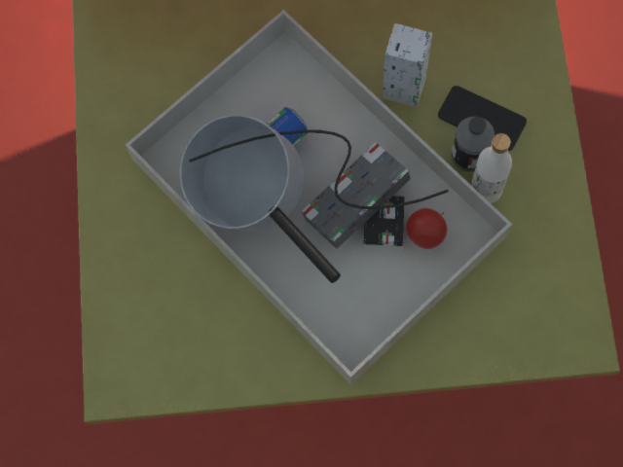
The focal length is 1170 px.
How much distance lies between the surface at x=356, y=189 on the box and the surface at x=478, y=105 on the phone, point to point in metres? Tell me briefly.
Roughly 0.3 m in a straight line.

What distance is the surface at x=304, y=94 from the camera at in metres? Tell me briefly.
Estimated at 2.26 m.

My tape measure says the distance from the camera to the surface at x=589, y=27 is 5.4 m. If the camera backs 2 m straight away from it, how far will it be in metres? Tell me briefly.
That comes to 7.4 m.

